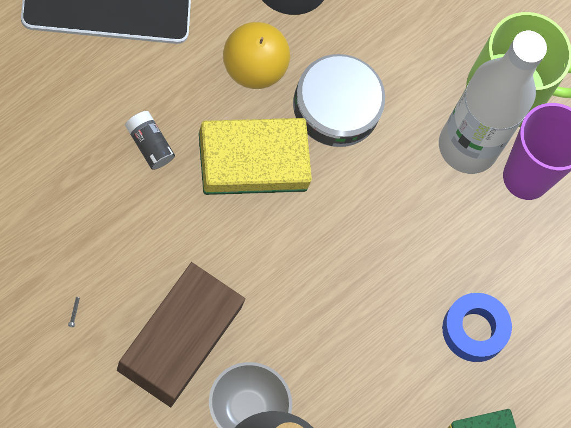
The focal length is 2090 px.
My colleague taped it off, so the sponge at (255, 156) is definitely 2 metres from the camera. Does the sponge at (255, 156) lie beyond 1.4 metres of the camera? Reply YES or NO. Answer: YES
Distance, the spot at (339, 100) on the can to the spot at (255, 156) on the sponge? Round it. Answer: approx. 0.1 metres
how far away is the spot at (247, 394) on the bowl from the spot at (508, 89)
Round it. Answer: approx. 0.4 metres
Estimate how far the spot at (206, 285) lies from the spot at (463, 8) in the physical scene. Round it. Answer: approx. 0.4 metres
